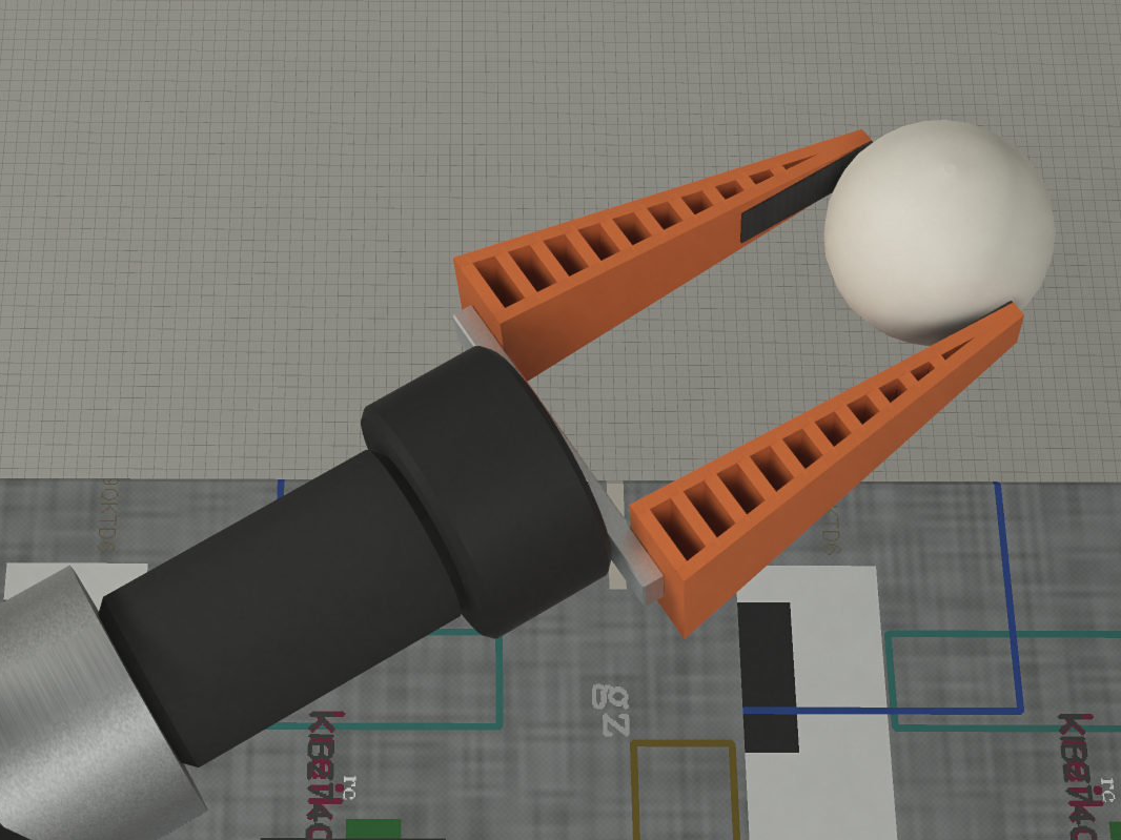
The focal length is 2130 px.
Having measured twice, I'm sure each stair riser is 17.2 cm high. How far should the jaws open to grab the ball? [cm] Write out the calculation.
Depth ≈ 52.6 cm
Opposite edges: (829, 269), (1044, 186)
Span in pixels = √((1044 - 829)² + (269 - 186)²) = 230 px
True span = depth · span in pixels / focal length = 52.6 · 230 / 2130 = 5.7 cm
